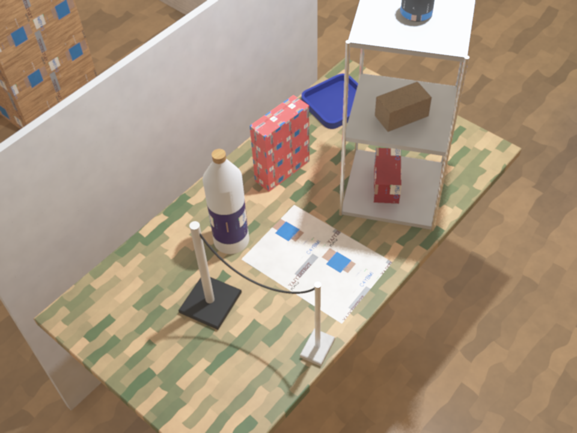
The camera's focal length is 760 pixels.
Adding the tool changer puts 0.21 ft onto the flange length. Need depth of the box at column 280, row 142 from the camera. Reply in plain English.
The camera sees the box at column 280, row 142 at a depth of 6.1 ft.
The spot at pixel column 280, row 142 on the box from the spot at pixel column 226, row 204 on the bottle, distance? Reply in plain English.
Between the spot at pixel column 280, row 142 on the box and the spot at pixel column 226, row 204 on the bottle, the distance is 0.9 ft.
